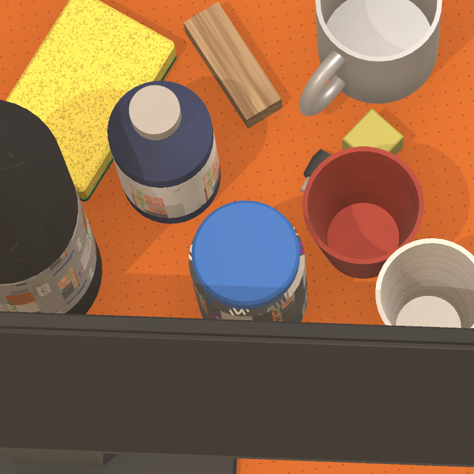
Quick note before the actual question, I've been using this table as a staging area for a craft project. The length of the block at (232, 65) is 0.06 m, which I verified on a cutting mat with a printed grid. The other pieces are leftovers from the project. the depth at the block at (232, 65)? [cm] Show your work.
Real size = 6.0 cm (your figure)
Edges: (199, 13), (266, 117)
Apparent size = sqrt((266 - 199)^2 + (117 - 13)^2) = 124 px
Focal length: about 2790 px
Depth = focal length * real size / apparent size = 2790 * 6.0 / 124 = 135.0 cm
